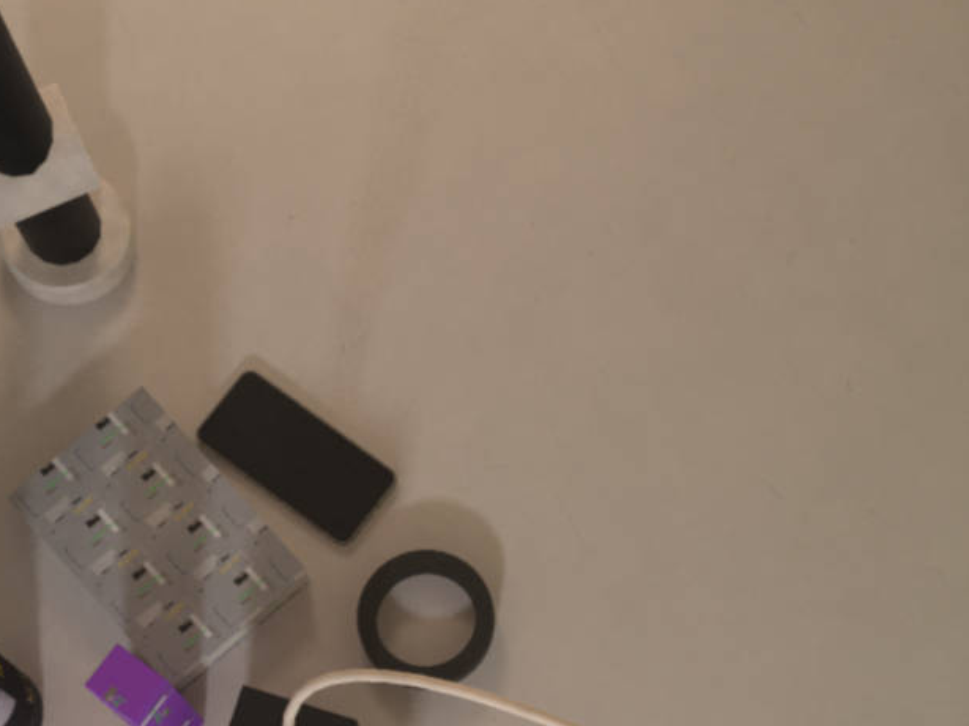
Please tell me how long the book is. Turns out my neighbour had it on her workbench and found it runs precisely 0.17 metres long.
0.17 metres
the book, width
~0.11 metres
